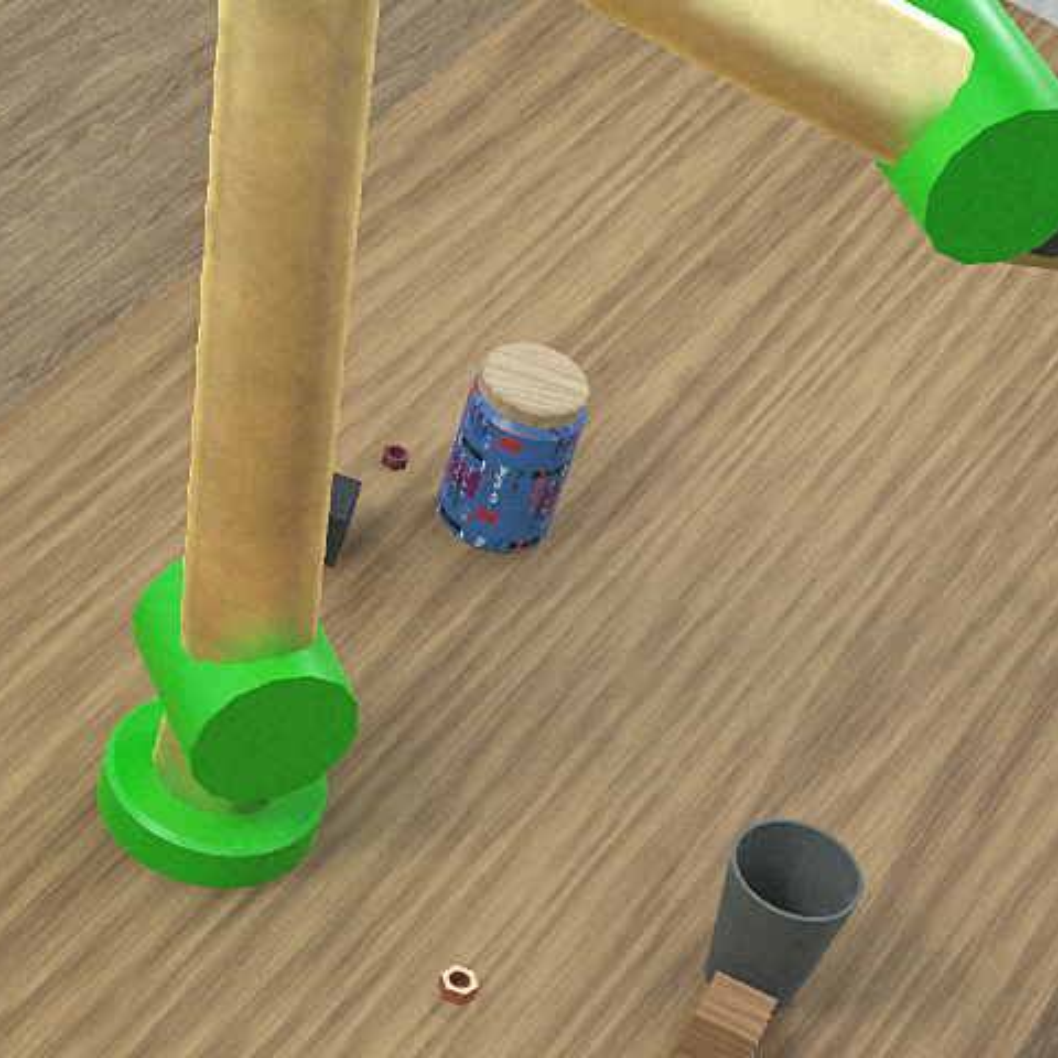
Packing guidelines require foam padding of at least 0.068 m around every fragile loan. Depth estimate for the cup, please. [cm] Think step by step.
True span ≈ 9.9 cm
Edges: (743, 981), (817, 828)
Span in the image = √((817 - 743)² + (981 - 828)²) = 170 px
Focal length ≈ 3680 px
Distance from the camera = focal length × true span / span in the image = 3680 × 9.9 / 170 = 214.3 cm
